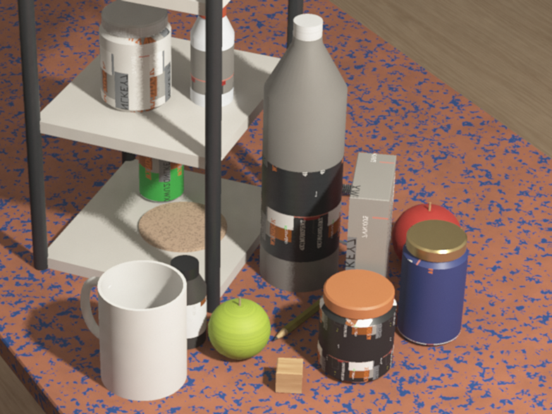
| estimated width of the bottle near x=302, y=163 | 0.09 metres |
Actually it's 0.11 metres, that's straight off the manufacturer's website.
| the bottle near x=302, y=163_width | 0.11 metres |
